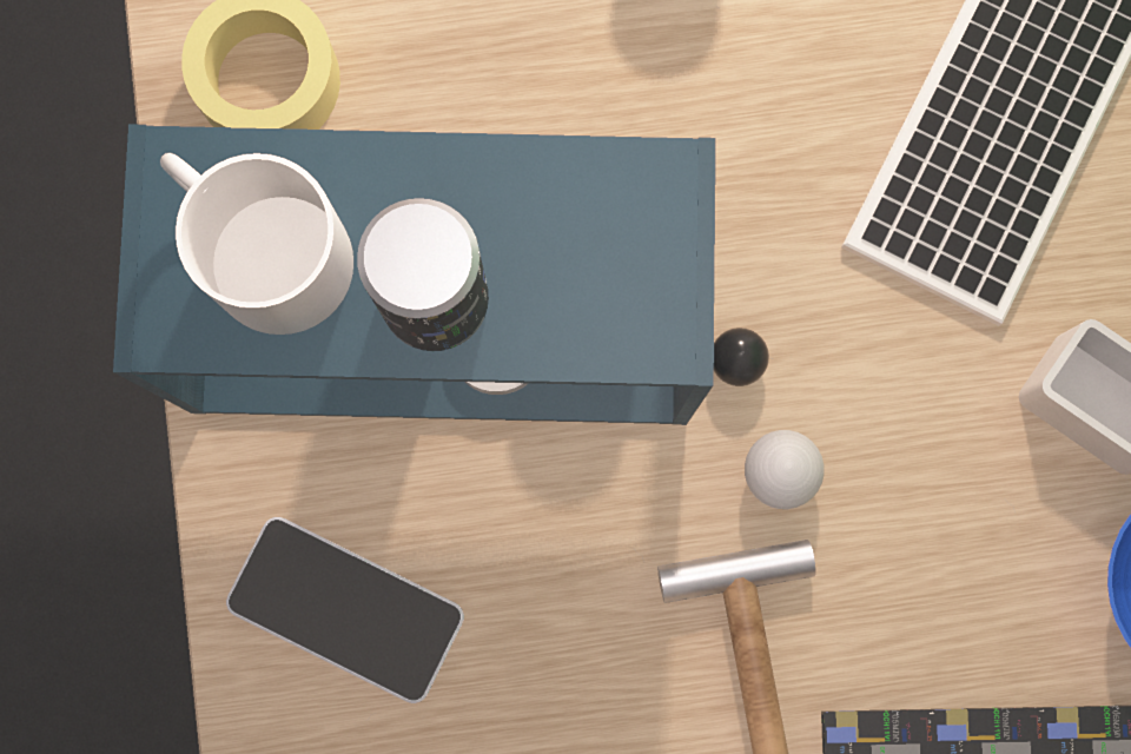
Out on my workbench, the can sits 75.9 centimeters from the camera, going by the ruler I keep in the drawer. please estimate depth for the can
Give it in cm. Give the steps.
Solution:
Distance from the camera ~ 75.9 cm (as stated)
No estimate is needed, so the answer is 75.9 cm.
